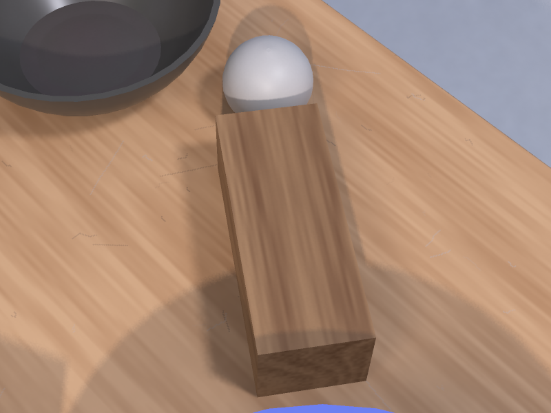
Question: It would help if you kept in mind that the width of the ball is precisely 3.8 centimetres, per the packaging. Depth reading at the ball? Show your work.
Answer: Real span ≈ 3.8 cm, as given
Edges: (222, 77), (310, 66)
Apparent span = √((310 − 222)² + (77 − 66)²) = 89 px
Focal length ≈ 1000 px
Distance = focal length × real span ÷ apparent span = 1000 × 3.8 ÷ 89 = 42.7 cm
